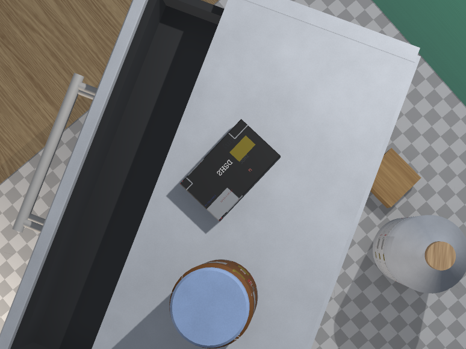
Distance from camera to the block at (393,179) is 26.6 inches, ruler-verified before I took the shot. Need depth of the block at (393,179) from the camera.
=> 26.6 inches.
